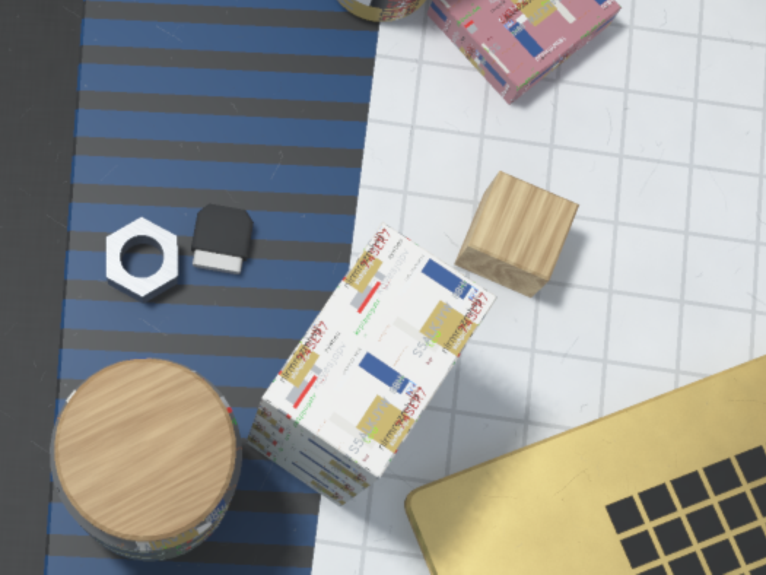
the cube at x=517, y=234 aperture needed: 5cm
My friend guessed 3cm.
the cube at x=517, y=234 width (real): 5cm
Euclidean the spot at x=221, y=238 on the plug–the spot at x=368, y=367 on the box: 19cm
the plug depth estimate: 84cm
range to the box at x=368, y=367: 67cm
